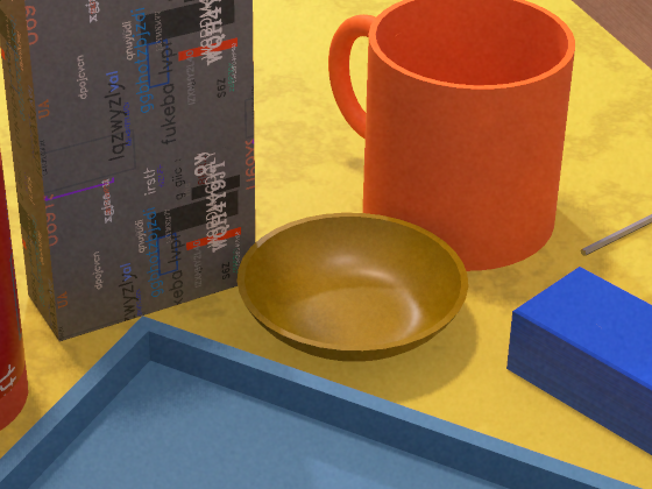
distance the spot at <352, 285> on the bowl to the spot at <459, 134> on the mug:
3.2 in
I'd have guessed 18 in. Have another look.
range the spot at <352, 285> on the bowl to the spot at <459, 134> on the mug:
3.2 in
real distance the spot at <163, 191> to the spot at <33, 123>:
2.6 in
